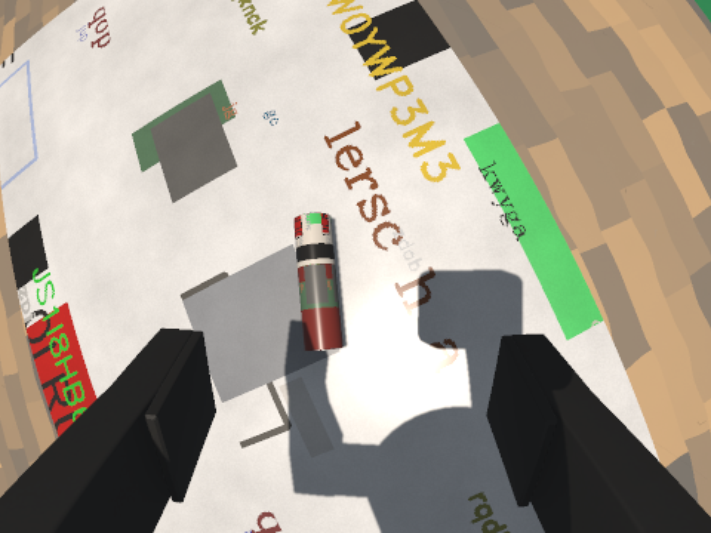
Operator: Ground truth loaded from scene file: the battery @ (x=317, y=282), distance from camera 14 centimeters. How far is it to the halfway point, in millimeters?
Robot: 70 millimetres
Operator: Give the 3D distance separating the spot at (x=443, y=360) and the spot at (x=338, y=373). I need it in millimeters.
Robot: 33 millimetres
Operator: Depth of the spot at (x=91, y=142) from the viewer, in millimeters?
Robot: 177 millimetres
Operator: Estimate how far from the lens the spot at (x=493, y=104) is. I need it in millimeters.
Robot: 152 millimetres
